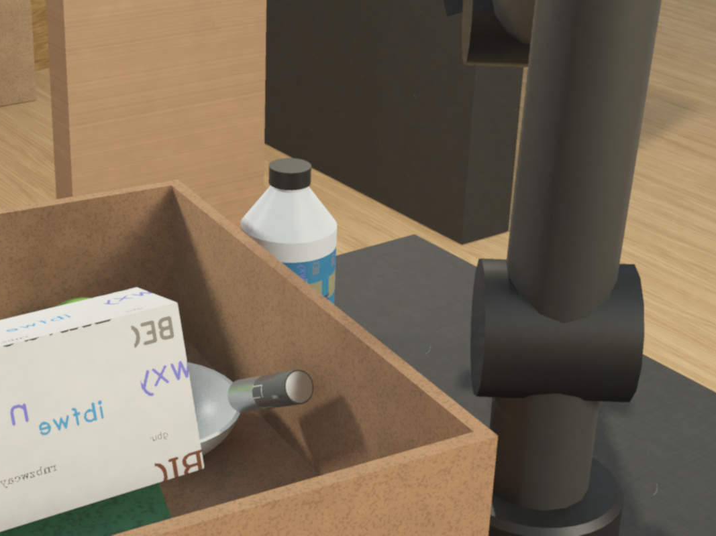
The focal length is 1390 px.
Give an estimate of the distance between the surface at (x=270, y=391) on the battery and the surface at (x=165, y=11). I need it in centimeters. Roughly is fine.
Approximately 148 cm

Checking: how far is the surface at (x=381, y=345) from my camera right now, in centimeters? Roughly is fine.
Approximately 80 cm

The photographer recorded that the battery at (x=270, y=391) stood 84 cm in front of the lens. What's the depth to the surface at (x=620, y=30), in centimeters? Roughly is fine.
Approximately 66 cm

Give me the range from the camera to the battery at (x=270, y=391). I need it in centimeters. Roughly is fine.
84 cm

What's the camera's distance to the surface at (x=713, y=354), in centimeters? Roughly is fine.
Approximately 246 cm

